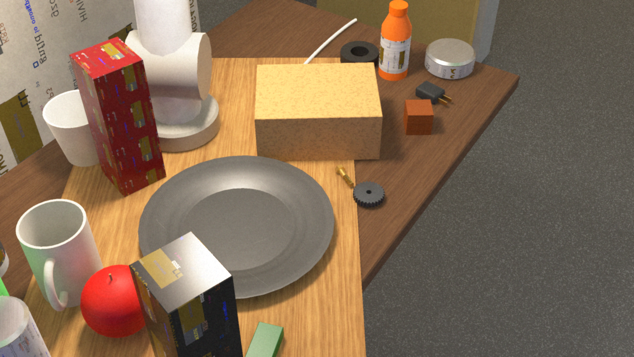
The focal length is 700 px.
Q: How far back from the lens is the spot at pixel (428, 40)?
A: I'd estimate 233.6cm.
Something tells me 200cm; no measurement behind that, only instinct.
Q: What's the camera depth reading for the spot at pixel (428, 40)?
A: I'd say 233.6cm.
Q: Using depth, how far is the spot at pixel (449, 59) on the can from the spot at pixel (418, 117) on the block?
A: Around 17.4cm, point to point.
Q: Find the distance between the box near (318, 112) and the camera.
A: Depth: 100.5cm.
